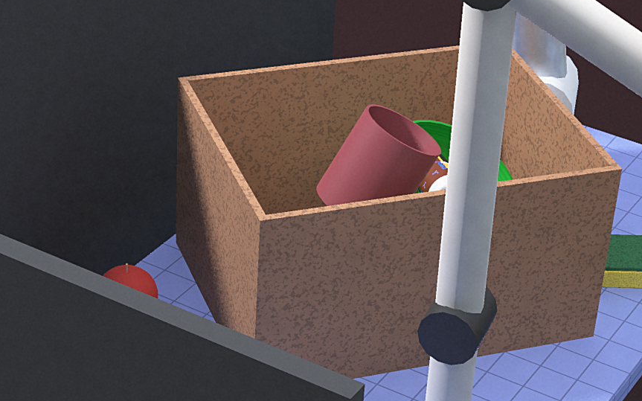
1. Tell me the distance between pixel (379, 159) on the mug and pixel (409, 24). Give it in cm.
Measured point to point, pixel (379, 159) on the mug and pixel (409, 24) are 229 cm apart.
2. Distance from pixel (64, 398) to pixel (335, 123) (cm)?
Going straight from pixel (335, 123) to pixel (64, 398) covers 78 cm.
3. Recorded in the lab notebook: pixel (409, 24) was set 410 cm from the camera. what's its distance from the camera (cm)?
The depth of pixel (409, 24) is 410 cm.
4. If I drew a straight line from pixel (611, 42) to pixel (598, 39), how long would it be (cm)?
The distance from pixel (611, 42) to pixel (598, 39) is 1 cm.
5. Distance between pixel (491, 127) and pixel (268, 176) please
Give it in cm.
In the real scene, pixel (491, 127) and pixel (268, 176) are separated by 56 cm, point to point.
